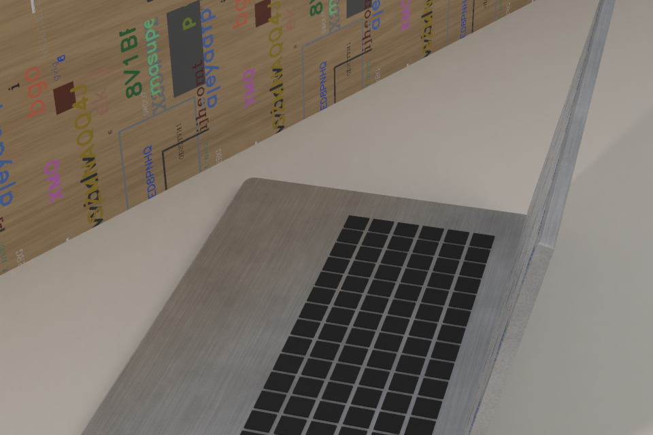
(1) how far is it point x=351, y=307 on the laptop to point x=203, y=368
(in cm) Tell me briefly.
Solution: 11.4 centimetres
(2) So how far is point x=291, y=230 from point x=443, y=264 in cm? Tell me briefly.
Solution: I'd say 11.9 centimetres.
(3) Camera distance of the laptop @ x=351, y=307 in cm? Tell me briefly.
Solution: I'd say 89 centimetres.
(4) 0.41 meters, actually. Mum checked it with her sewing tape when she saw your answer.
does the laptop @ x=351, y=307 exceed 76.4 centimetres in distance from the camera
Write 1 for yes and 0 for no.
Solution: 0
